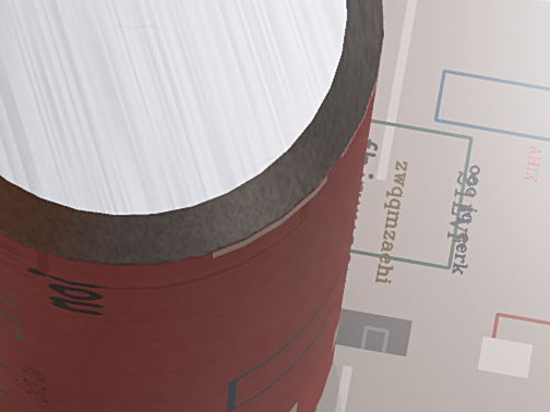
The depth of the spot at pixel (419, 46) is 23.4 inches.
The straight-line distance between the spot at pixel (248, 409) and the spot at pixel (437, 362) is 2.3 inches.
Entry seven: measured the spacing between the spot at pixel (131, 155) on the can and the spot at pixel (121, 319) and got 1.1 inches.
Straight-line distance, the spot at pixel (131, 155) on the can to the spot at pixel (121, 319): 1.1 inches.
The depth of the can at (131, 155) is 17.1 inches.
